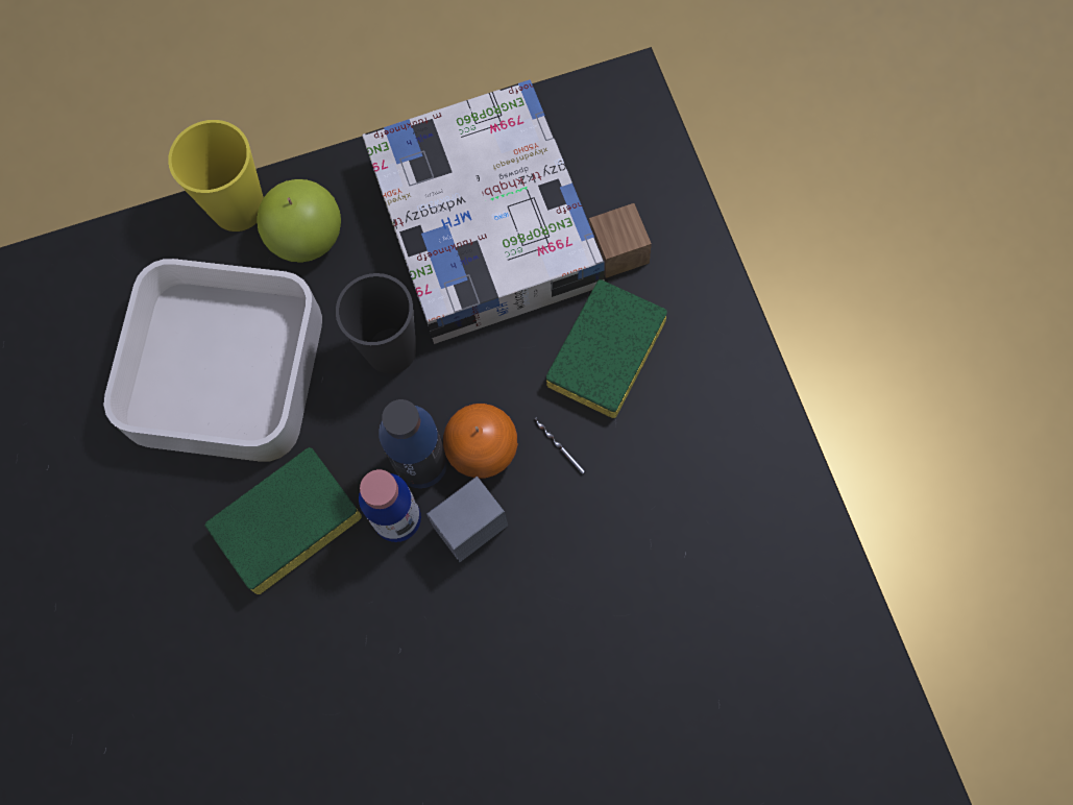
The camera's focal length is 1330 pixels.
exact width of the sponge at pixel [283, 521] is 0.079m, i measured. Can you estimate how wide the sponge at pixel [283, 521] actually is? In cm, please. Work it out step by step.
Real span = 7.9 cm, as given
So the width is 7.9 cm.
